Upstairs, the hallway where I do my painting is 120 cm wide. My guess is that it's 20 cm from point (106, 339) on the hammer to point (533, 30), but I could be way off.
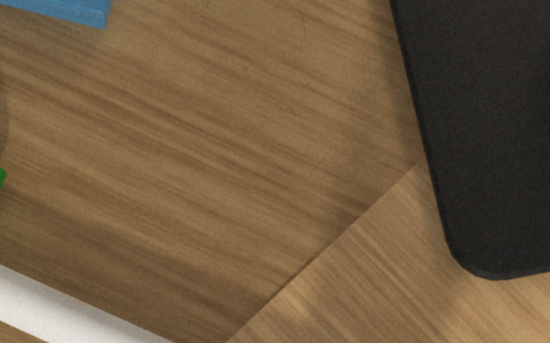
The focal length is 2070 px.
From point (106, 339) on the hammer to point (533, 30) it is 26.7 cm.
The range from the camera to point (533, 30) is 105.2 cm.
